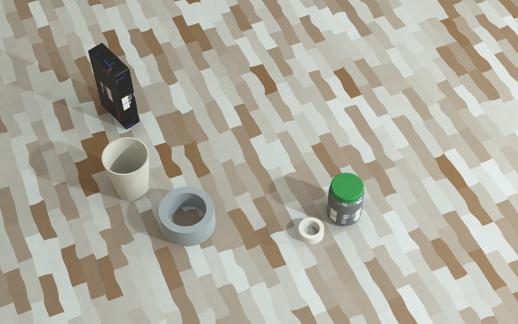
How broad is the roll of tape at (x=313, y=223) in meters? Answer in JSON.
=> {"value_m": 0.05}
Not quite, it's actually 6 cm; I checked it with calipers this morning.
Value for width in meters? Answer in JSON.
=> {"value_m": 0.06}
